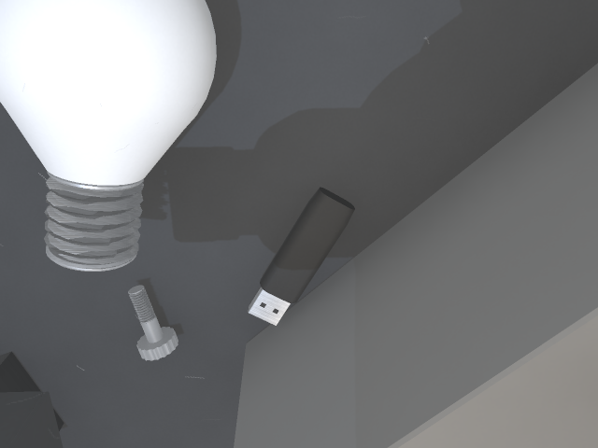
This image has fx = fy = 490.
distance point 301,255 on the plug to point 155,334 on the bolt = 62 mm
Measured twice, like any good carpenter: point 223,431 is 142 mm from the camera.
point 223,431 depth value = 142 mm
